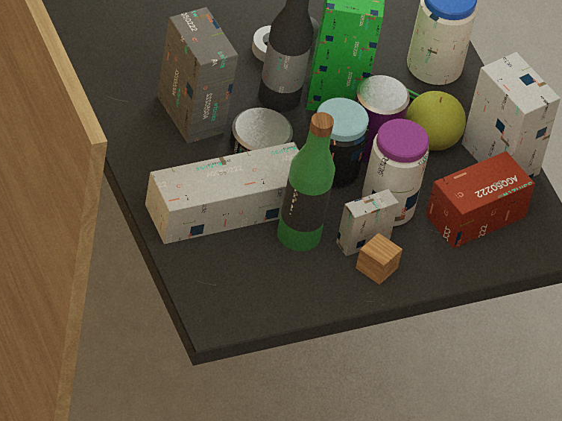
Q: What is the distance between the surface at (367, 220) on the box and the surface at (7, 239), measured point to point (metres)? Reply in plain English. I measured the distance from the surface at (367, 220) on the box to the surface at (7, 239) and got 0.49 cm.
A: That 0.49 cm doesn't fit this picture. I'd estimate 0.49m.
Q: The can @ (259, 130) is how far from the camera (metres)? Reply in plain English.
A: Close to 4.81m.
